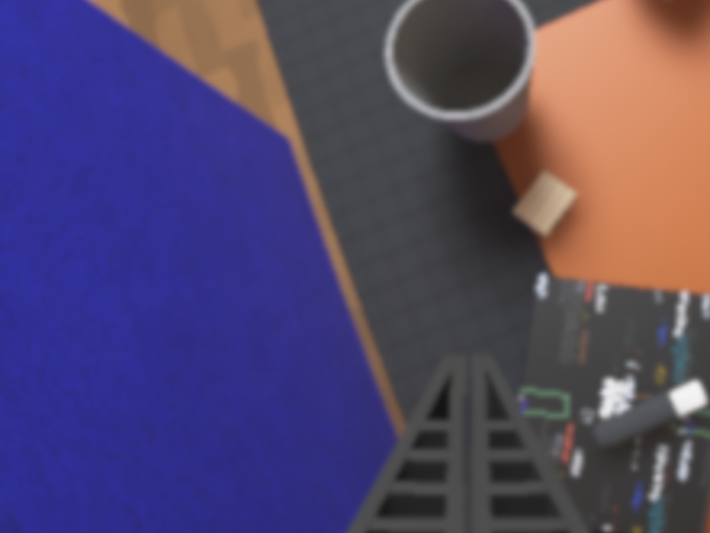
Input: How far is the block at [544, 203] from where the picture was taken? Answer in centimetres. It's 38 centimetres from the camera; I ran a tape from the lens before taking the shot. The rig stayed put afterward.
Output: 38 centimetres.
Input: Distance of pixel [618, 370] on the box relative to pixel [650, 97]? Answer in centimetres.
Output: Approximately 14 centimetres.
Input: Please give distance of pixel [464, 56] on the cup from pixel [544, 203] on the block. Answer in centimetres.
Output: Approximately 9 centimetres.
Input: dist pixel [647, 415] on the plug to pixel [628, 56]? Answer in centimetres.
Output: Approximately 18 centimetres.
